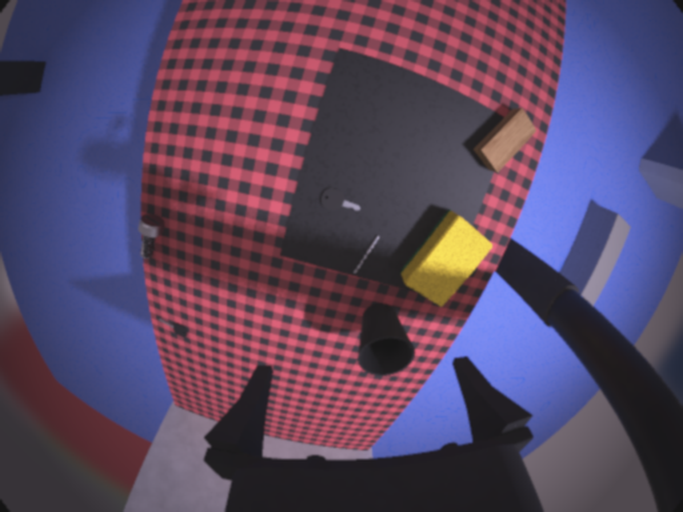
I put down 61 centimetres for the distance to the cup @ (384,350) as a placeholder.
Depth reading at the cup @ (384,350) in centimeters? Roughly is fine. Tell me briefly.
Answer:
Roughly 33 centimetres.
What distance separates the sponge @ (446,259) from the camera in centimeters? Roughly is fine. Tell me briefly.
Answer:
Its depth is about 28 centimetres.
